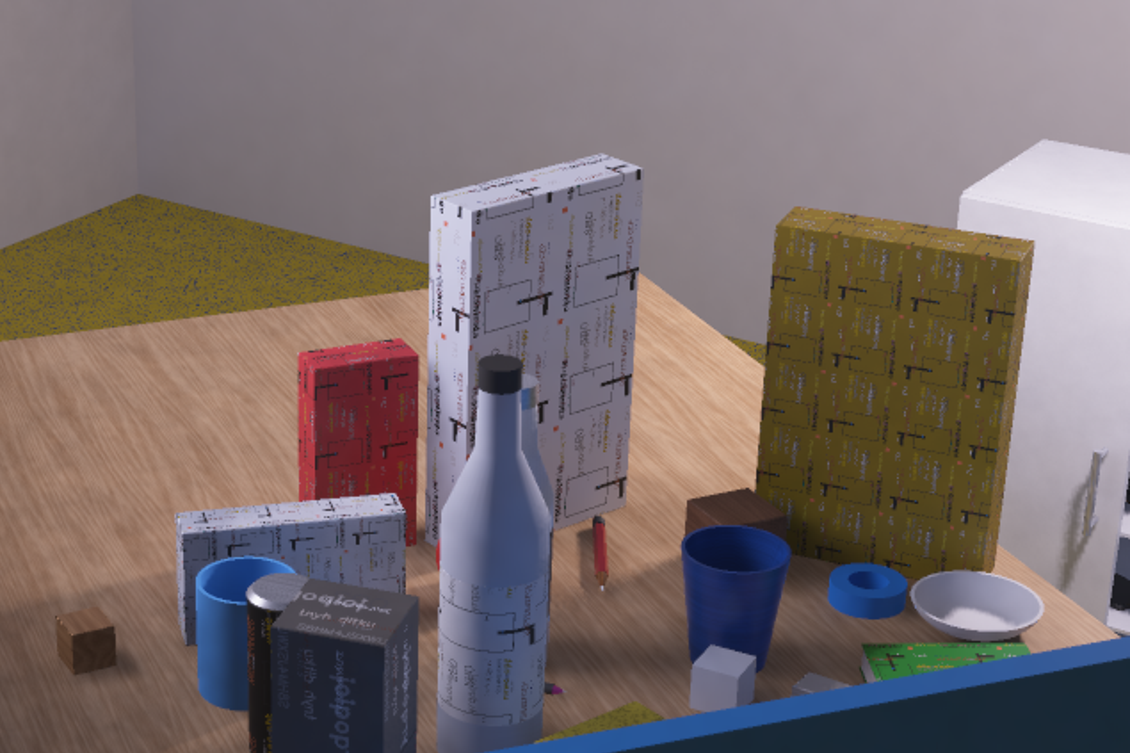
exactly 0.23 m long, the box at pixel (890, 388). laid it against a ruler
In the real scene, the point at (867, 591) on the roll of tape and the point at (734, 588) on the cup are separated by 0.15 m, point to point.
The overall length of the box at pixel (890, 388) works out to 0.23 m.
